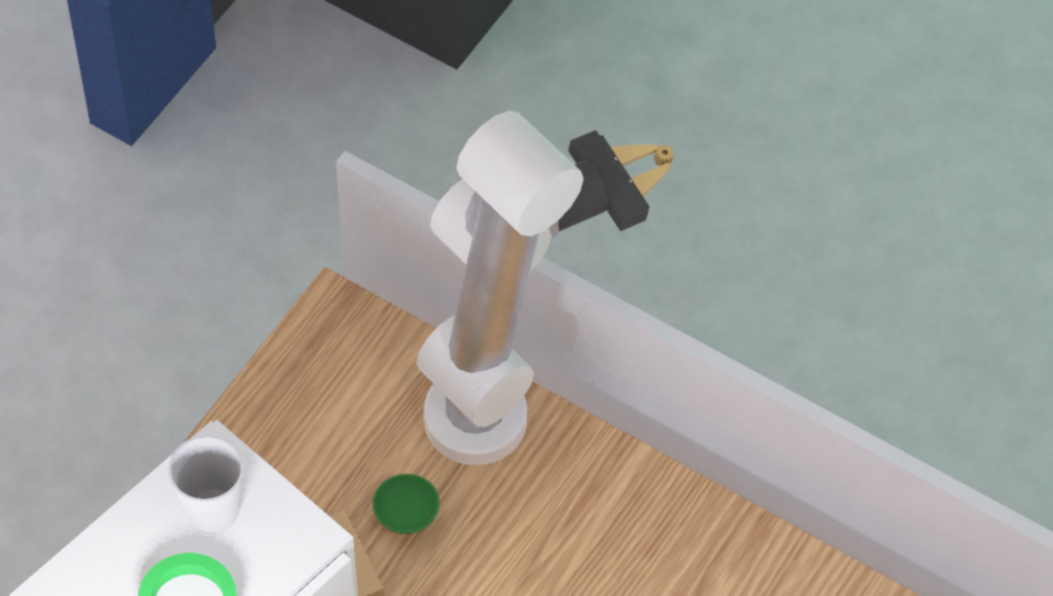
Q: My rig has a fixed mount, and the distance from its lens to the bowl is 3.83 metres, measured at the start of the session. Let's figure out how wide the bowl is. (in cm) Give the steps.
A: Depth = 383.0 cm (your figure)
Endpoints: (373, 503), (438, 503)
Apparent size = 438 - 373 = 65 px
Focal length ~ 3170 px
Actual size = depth * apparent size / focal length = 383.0 * 65 / 3170 = 7.9 cm
